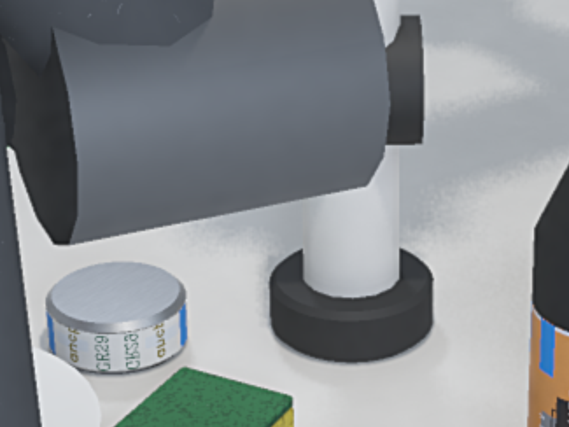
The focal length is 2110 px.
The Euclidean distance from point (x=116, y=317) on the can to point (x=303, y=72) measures 58.4 cm.
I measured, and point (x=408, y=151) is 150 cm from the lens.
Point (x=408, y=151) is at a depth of 150 cm.
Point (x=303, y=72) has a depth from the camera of 66.9 cm.
